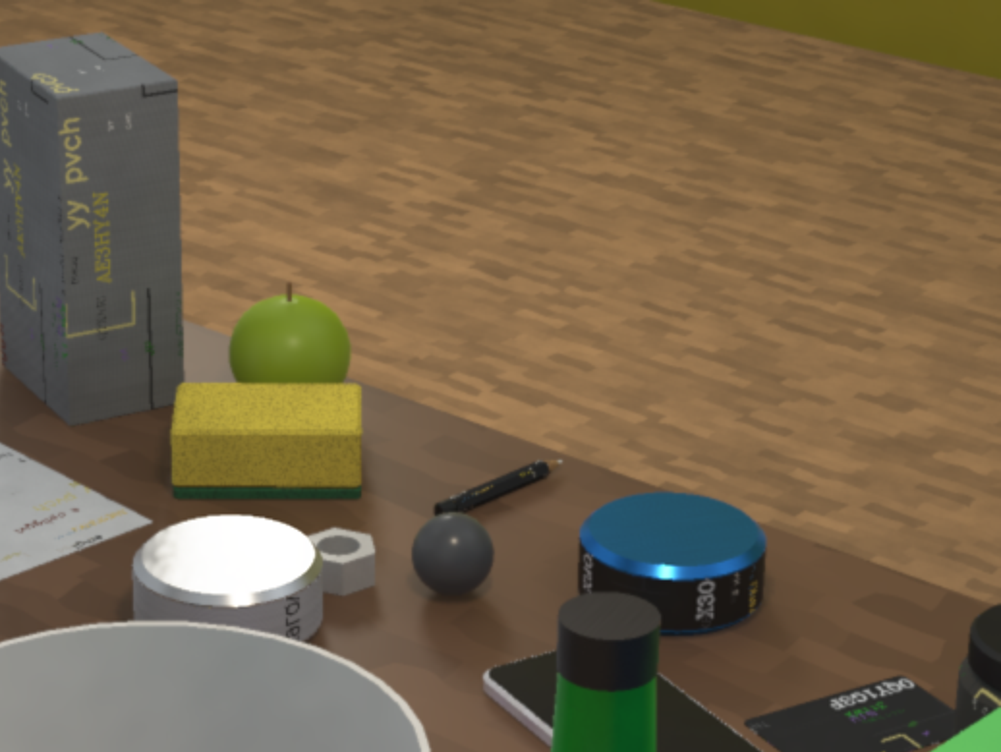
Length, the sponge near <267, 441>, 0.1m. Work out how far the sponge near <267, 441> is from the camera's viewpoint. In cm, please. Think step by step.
Physical span = 10.0 cm (your figure)
Edges: (172, 441), (360, 441)
Span in the image = 360 − 172 = 188 px
Focal length ≈ 3060 px
Distance from the camera = focal length × physical span / span in the image = 3060 × 10.0 / 188 = 162.8 cm
